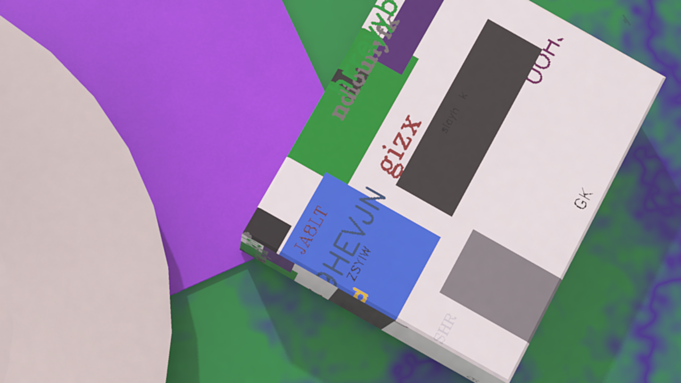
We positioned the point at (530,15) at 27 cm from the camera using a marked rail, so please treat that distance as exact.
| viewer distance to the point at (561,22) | 27 cm |
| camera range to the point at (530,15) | 27 cm |
